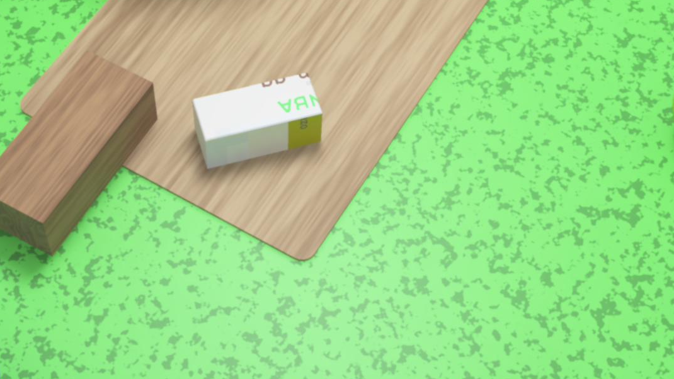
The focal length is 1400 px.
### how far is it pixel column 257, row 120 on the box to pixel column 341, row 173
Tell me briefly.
Roughly 6.5 centimetres.

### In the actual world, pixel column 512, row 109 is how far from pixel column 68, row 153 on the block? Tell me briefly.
Somewhere around 29 centimetres.

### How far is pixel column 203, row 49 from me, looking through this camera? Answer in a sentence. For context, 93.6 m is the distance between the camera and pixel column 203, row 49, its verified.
It looks closer to 93.6 centimetres, so I'd double-check that 93.6 m.

